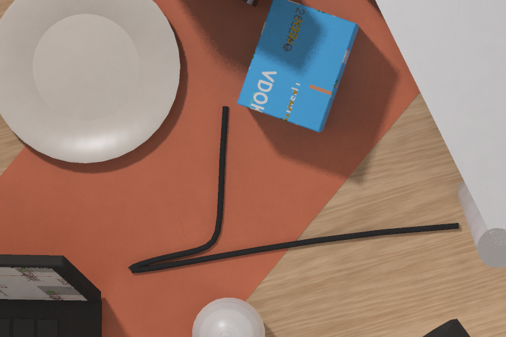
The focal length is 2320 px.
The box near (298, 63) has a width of 0.07 m.
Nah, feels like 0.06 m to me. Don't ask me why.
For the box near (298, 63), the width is 0.07 m.
